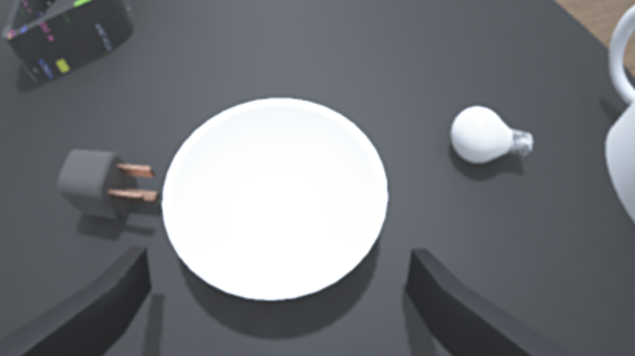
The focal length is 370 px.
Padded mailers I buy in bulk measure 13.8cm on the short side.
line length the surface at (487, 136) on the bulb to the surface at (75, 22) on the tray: 24.3cm
